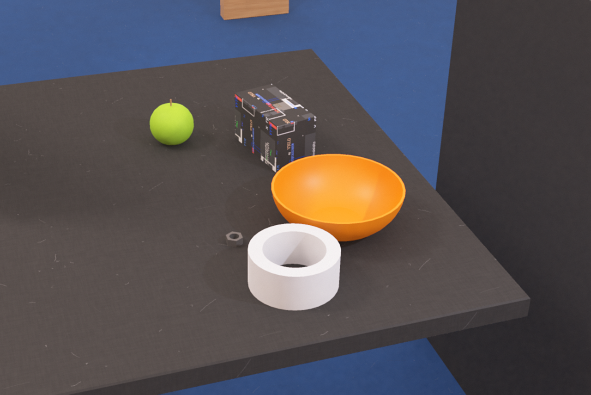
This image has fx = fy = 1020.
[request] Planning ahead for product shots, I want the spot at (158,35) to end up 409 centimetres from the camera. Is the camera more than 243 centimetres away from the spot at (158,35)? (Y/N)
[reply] Y
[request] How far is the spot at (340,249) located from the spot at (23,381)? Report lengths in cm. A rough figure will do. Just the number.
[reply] 39
